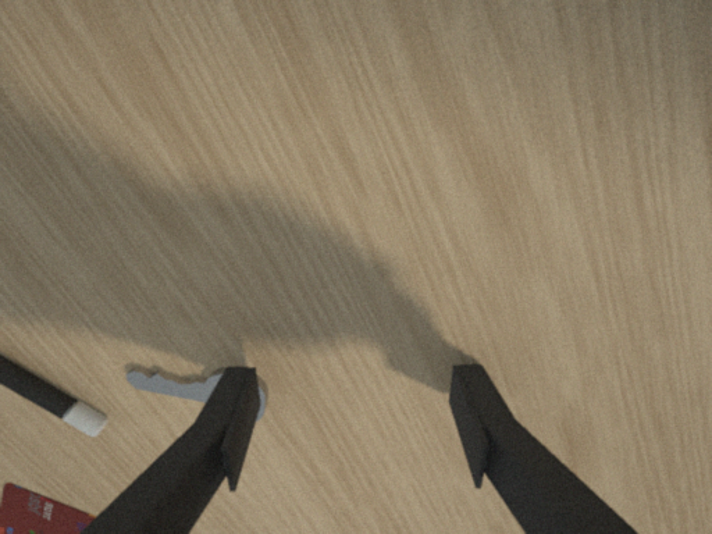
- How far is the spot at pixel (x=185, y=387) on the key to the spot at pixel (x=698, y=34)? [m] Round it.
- 0.16 m
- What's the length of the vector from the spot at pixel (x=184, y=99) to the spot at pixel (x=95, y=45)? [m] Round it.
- 0.02 m
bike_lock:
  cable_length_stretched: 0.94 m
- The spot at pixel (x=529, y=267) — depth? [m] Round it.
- 0.1 m
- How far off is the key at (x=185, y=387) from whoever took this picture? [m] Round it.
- 0.13 m
